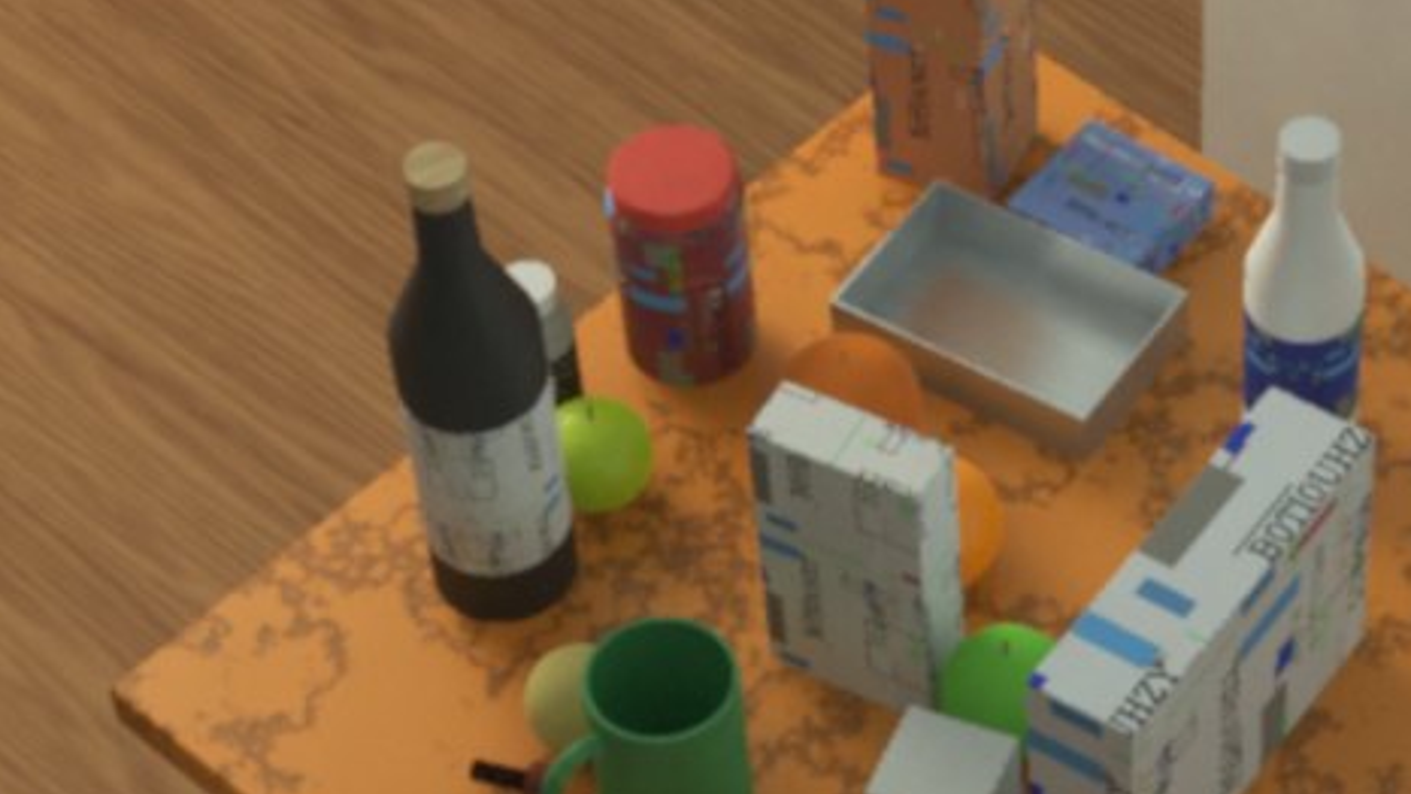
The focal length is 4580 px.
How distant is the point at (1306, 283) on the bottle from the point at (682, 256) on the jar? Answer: Approximately 0.33 meters.
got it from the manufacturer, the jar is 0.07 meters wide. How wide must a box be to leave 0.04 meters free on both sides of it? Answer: 0.15 meters.
